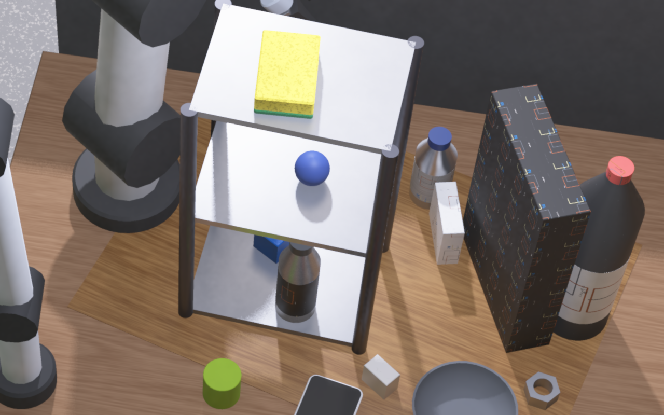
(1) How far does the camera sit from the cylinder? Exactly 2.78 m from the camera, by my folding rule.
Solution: It's 2.78 m.
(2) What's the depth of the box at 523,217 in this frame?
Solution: The camera is 2.71 m from the box at 523,217.
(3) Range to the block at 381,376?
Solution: The depth is 2.82 m.
